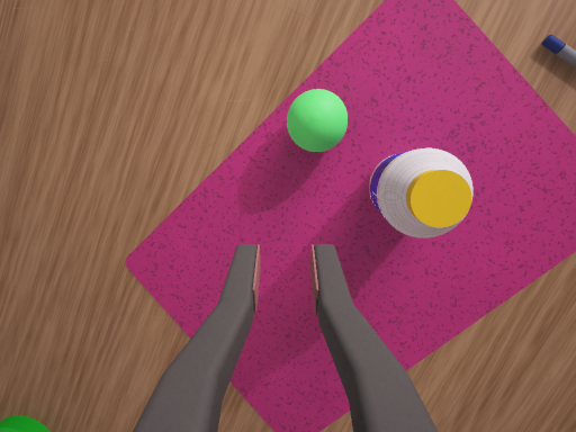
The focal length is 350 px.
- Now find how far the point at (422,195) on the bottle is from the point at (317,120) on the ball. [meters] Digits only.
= 0.1
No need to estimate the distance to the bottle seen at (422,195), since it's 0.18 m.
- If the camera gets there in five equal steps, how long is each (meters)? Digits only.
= 0.036
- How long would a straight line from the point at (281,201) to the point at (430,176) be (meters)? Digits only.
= 0.151
